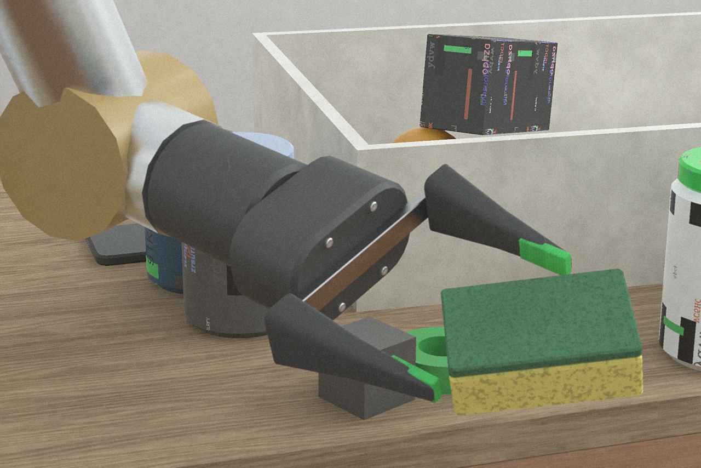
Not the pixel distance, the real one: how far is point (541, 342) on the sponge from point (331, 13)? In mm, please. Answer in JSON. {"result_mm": 3410}
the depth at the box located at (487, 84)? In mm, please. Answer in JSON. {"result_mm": 1170}
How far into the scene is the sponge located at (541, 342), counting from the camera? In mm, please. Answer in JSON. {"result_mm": 658}
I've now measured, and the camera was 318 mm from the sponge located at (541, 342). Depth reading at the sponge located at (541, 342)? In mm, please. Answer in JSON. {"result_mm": 318}
